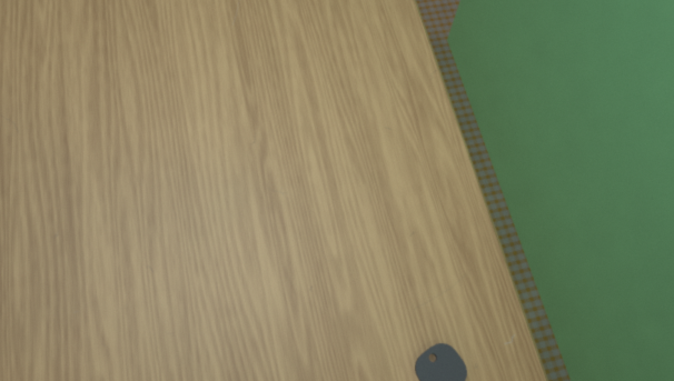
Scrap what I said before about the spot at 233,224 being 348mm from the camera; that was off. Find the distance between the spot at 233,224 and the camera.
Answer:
Relative to the camera, the spot at 233,224 sits at a depth of 271mm.
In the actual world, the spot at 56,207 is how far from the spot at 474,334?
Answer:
Measured in 3D, the distance from the spot at 56,207 to the spot at 474,334 is 224mm.
